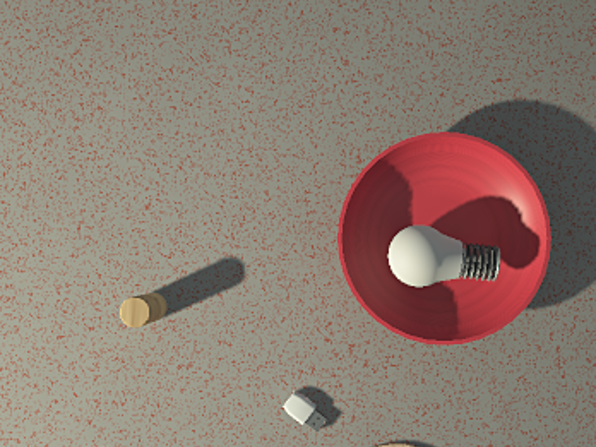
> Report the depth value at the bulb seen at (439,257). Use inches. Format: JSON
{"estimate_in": 14.7}
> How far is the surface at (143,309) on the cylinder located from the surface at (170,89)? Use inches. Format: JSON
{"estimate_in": 6.5}
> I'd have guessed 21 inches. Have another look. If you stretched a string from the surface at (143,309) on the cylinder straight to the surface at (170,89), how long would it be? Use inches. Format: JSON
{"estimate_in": 6.5}
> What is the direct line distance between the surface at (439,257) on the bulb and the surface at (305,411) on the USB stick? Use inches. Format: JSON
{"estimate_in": 5.9}
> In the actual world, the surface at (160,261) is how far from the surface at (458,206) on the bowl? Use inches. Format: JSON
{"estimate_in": 8.9}
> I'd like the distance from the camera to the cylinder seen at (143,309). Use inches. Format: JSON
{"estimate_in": 15.9}
